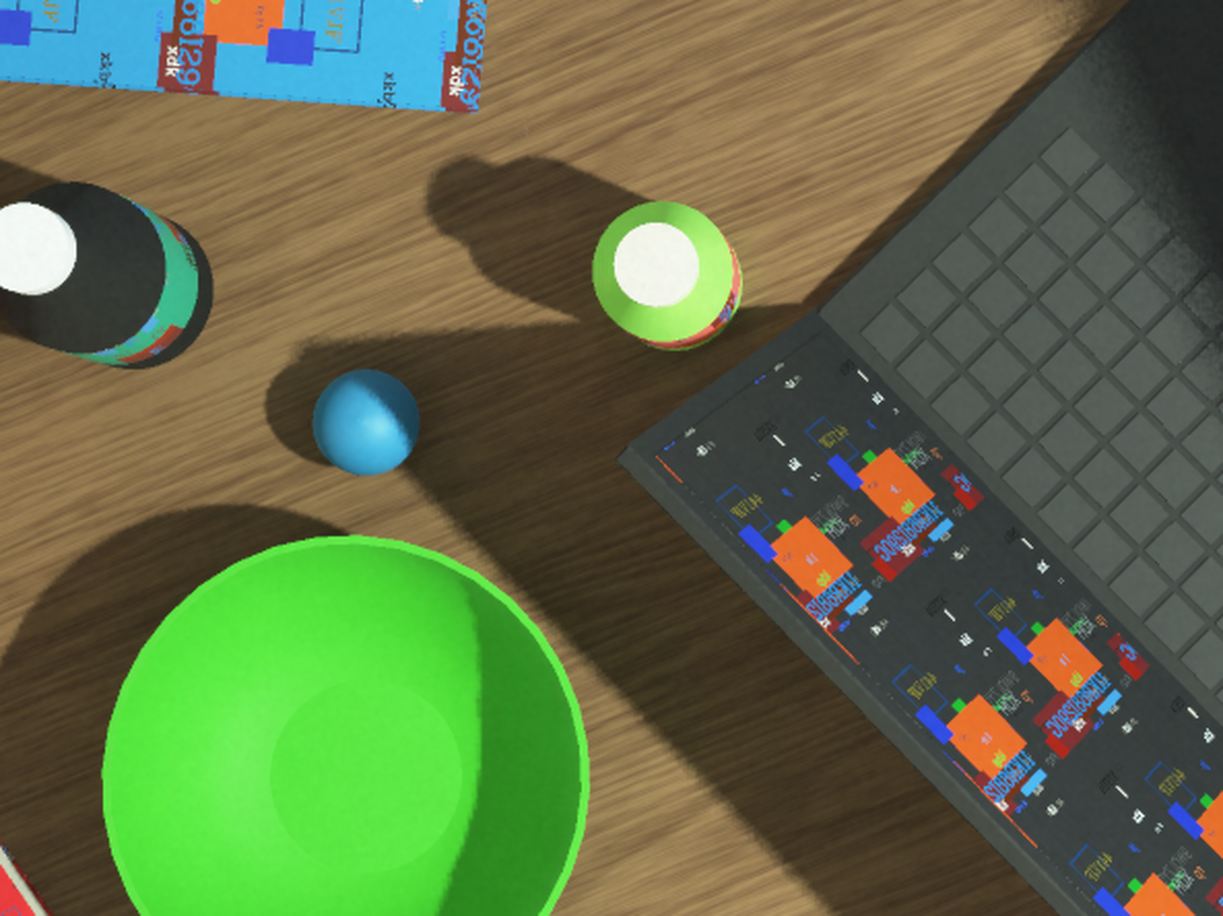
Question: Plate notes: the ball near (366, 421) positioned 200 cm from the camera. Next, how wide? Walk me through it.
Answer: Depth ≈ 200.0 cm (your figure)
Endpoints: (314, 422), (419, 422)
Size in pixels = 419 - 314 = 105 px
Focal length ≈ 5510 px
True size = depth · size in pixels / focal length = 200.0 · 105 / 5510 = 3.8 cm
